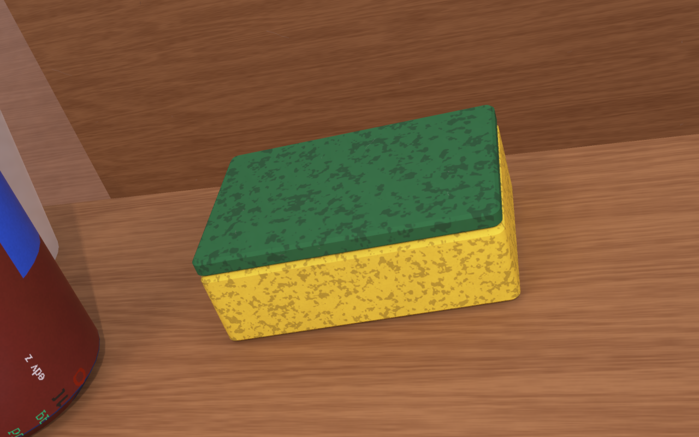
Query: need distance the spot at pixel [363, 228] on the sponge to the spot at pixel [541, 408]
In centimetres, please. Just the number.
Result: 7
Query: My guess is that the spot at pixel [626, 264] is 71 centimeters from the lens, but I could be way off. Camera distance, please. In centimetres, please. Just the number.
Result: 26.4
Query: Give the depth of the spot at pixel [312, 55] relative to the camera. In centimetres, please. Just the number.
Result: 62.3
